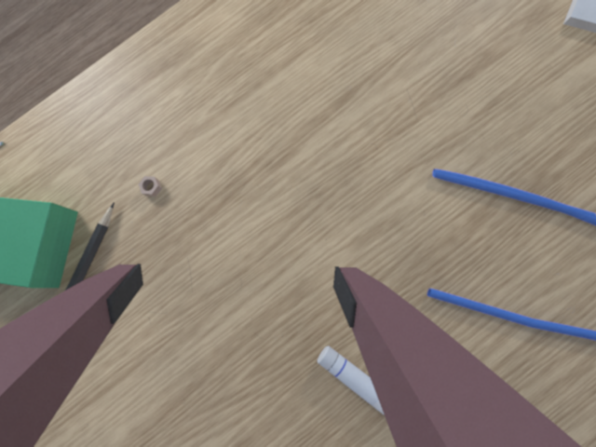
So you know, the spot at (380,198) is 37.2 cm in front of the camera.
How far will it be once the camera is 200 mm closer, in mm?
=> 172 mm
